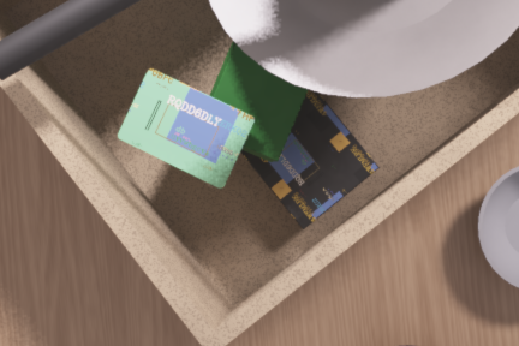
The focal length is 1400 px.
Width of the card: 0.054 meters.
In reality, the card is 0.054 meters wide.
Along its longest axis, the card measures 0.086 meters.
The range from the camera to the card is 0.966 meters.
